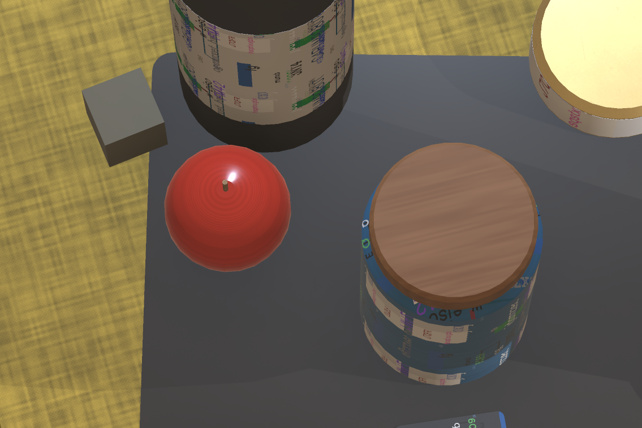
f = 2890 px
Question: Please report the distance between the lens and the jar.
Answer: 129 centimetres

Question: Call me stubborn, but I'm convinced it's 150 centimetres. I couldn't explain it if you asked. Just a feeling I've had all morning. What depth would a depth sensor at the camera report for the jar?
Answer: 129 centimetres

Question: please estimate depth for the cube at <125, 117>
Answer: 143 centimetres

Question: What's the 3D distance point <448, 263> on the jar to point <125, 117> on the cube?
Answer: 21 centimetres

